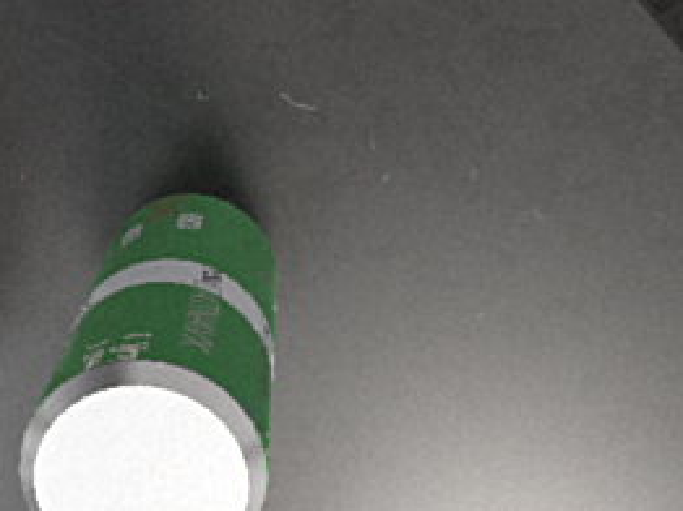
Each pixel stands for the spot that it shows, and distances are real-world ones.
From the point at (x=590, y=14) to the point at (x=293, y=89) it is 8.9 cm.
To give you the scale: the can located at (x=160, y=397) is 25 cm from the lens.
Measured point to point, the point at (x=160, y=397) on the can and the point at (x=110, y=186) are 13.5 cm apart.
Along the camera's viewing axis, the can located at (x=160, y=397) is 25 cm out.
